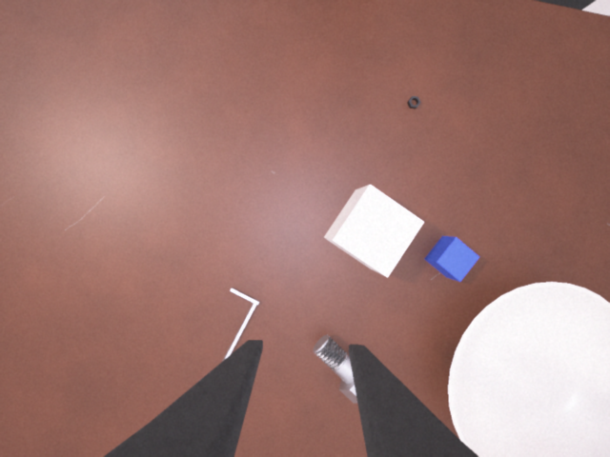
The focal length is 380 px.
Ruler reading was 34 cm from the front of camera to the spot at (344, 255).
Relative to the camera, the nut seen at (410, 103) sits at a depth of 33.7 cm.
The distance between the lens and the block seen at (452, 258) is 32 cm.
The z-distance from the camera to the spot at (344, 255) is 34 cm.
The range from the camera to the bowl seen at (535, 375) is 35.4 cm.
